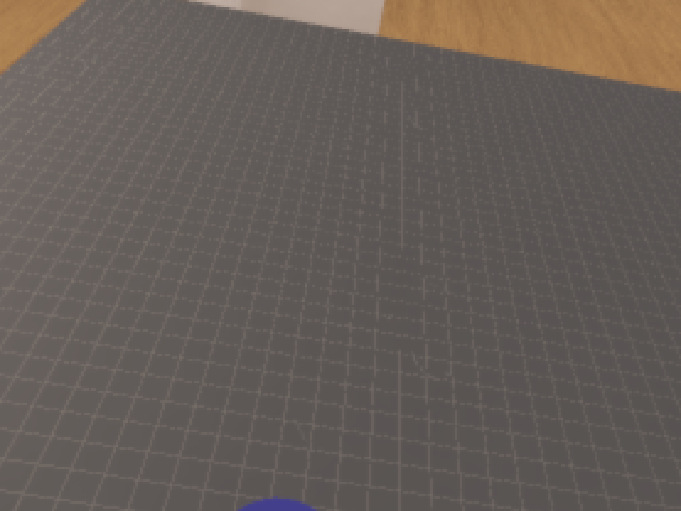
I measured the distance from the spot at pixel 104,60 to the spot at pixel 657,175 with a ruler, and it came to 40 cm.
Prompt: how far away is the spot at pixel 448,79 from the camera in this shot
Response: about 52.7 cm

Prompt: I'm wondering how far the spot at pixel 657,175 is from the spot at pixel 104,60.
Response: 40 cm

